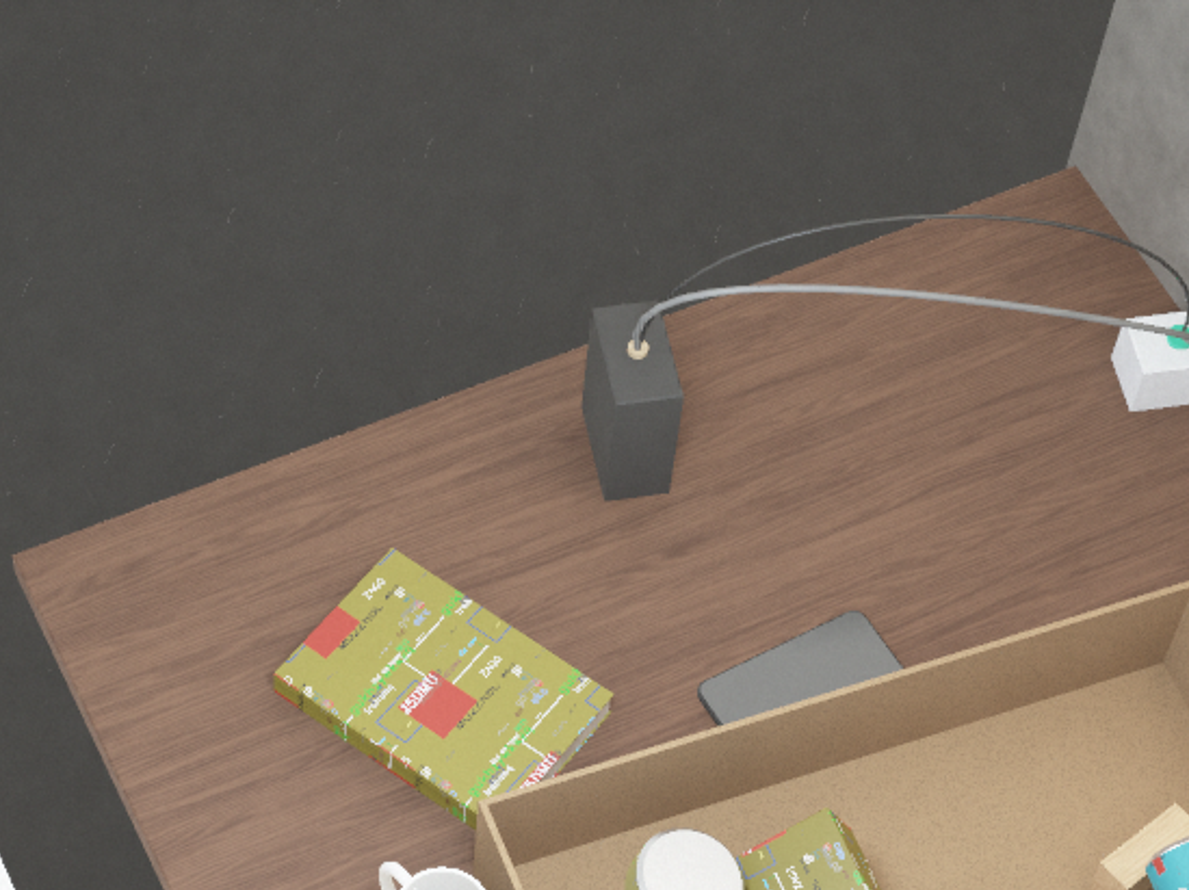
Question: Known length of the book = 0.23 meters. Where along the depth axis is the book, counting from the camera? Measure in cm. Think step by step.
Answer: Actual size ~ 23.0 cm, as given
Opposite edges: (330, 615), (558, 772)
Apparent size = sqrt((558 - 330)**2 + (772 - 615)**2) = 277 px
Focal length ~ 3240 px
Distance = focal length * actual size / apparent size = 3240 * 23.0 / 277 = 269.0 cm
